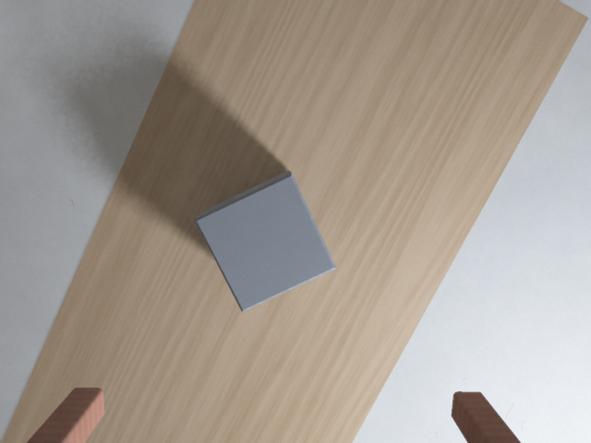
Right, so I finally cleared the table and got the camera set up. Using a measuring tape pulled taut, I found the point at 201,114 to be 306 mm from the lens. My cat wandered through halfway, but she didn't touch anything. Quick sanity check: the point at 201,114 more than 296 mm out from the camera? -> Yep.
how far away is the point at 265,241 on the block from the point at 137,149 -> Approximately 131 mm.
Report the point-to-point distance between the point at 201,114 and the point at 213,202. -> Approximately 66 mm.
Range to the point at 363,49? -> Approximately 304 mm.
